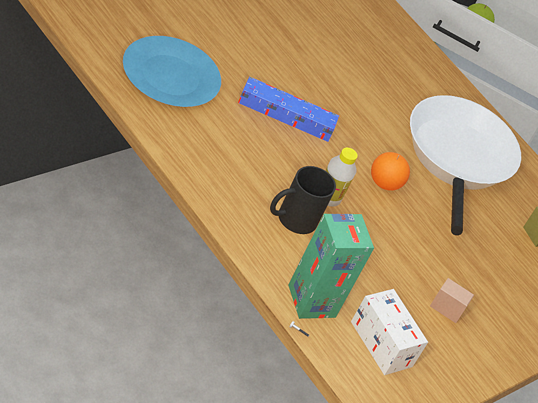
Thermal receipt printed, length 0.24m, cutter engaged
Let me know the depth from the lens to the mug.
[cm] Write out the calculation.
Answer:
Physical size ≈ 12.2 cm
Opposite edges: (287, 228), (317, 167)
Apparent size = √((317 - 287)² + (228 - 167)²) = 68 px
Focal length ≈ 1460 px
Depth = focal length × physical size / apparent size = 1460 × 12.2 / 68 = 261.9 cm
